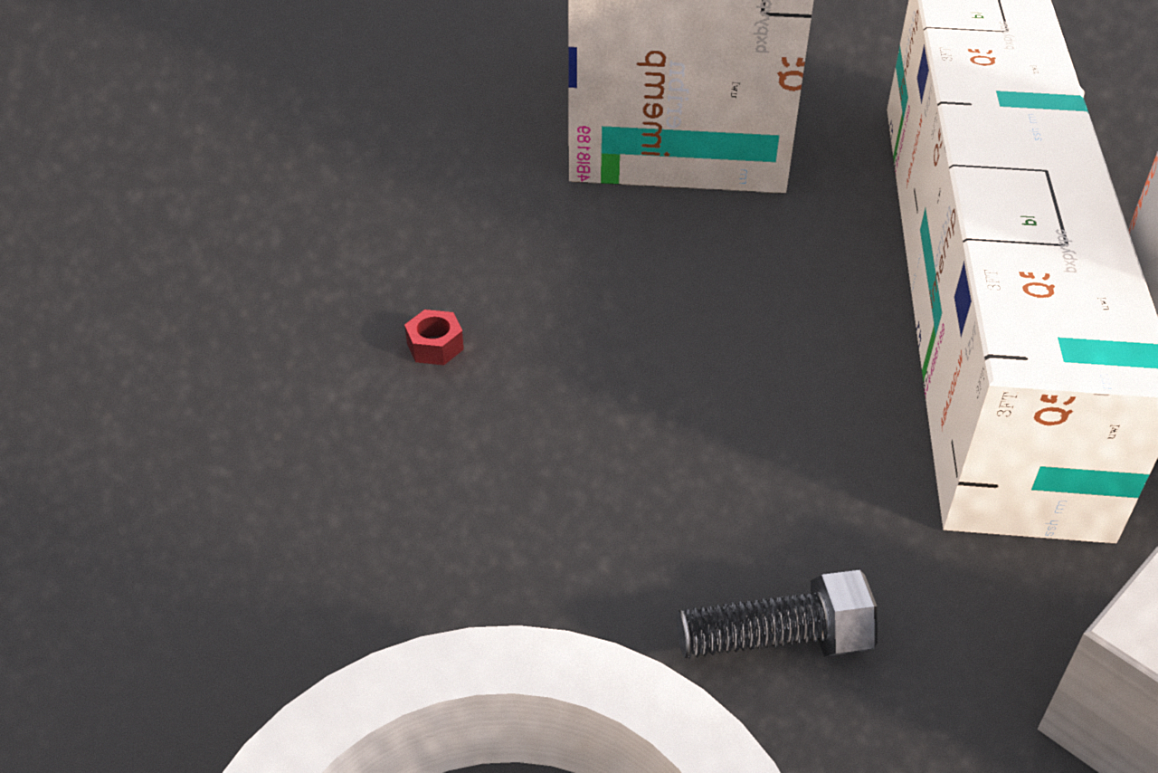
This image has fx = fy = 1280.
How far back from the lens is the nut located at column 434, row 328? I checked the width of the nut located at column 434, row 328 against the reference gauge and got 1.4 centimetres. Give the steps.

Physical size ≈ 1.4 cm, as given
Edges: (406, 341), (461, 334)
Size in pixels = sqrt((461 - 406)^2 + (341 - 334)^2) = 55 px
Distance = focal length * physical size / size in pixels = 1280 * 1.4 / 55 = 32.6 cm
